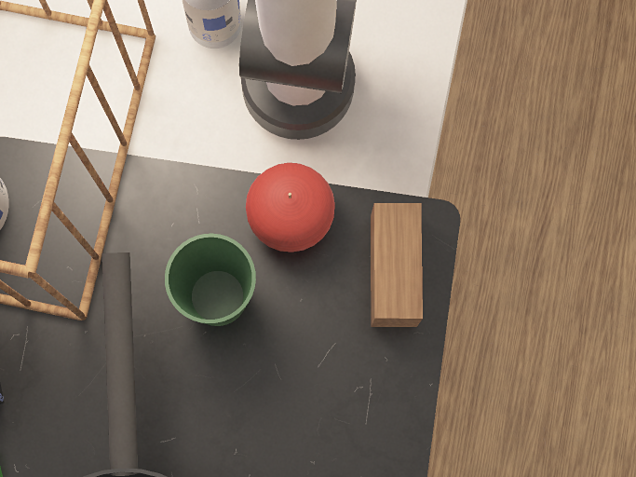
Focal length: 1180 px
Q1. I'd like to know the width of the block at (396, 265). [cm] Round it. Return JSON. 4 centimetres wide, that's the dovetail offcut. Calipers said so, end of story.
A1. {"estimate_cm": 4}

